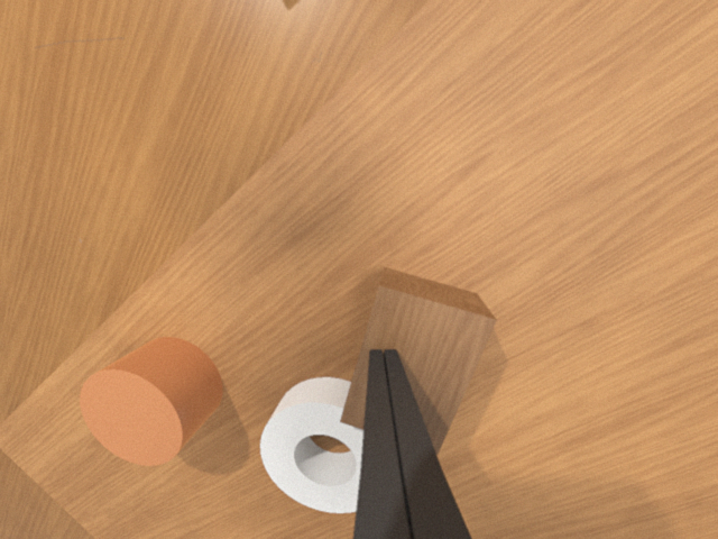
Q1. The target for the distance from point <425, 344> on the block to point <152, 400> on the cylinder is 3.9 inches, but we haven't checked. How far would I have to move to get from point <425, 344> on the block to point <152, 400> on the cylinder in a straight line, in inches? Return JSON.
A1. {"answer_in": 5}

